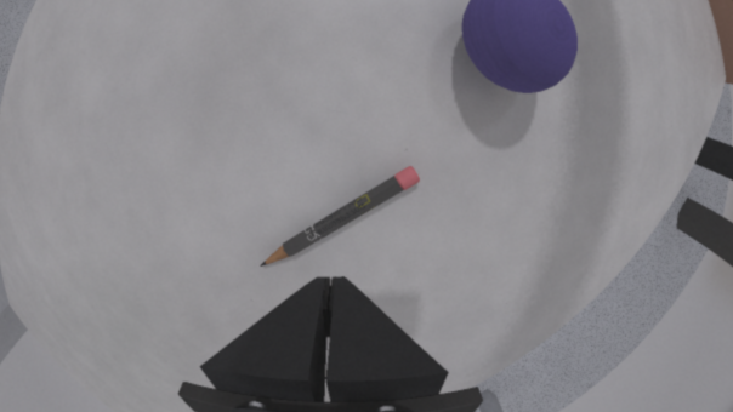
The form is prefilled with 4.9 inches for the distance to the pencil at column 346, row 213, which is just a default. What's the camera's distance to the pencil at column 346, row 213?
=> 6 inches
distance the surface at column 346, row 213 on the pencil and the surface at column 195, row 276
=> 5.2 inches
